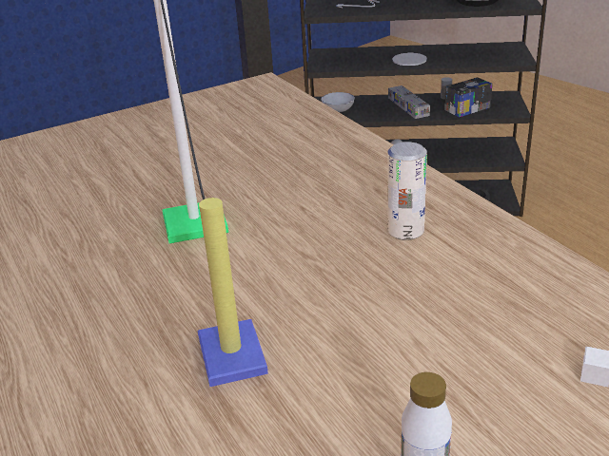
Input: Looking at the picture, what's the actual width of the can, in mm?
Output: About 51 millimetres.
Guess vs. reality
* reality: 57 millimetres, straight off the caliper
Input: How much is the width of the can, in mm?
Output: 57 millimetres.
